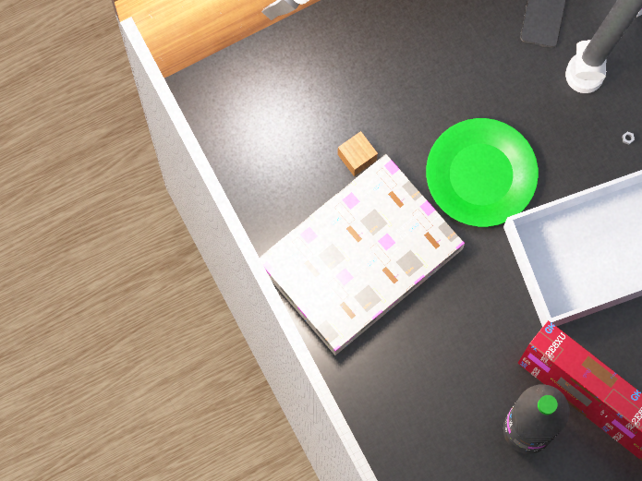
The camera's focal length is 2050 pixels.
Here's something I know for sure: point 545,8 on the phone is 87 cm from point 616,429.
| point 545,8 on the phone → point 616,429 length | 87 cm |
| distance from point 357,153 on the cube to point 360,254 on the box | 20 cm |
